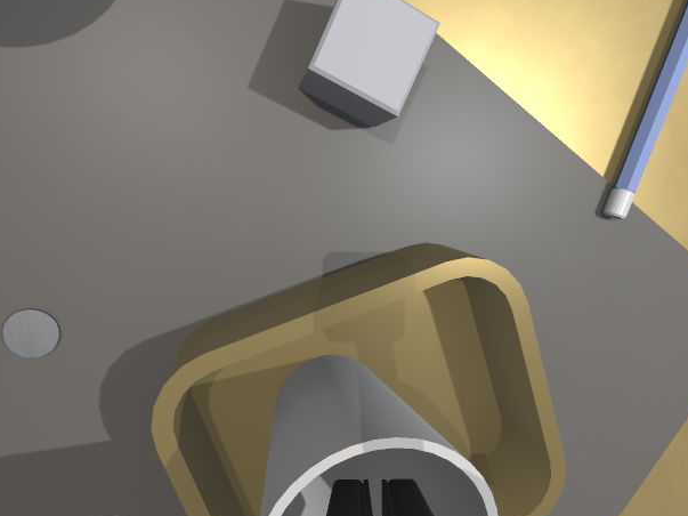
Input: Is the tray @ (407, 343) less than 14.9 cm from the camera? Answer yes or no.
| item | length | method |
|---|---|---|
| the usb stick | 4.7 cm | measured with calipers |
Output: no
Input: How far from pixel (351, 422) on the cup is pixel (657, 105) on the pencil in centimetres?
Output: about 20.1 cm
